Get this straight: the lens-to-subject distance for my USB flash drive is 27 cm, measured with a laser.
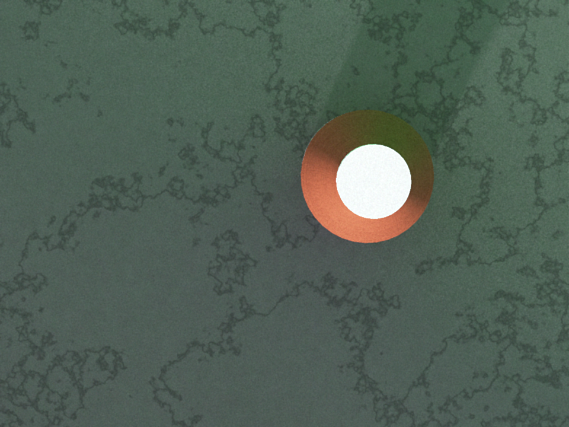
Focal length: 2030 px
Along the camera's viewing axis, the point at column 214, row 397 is 106 cm out.
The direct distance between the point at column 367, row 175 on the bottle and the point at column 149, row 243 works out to 26 cm.
